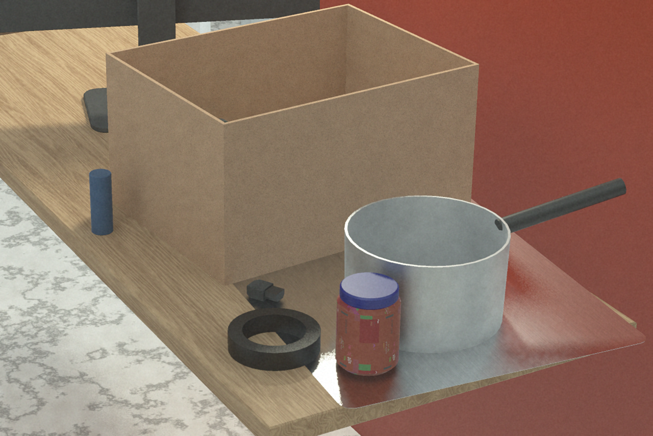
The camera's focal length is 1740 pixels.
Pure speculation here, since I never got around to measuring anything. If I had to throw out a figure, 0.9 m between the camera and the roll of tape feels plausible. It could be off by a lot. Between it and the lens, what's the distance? approx. 2 m
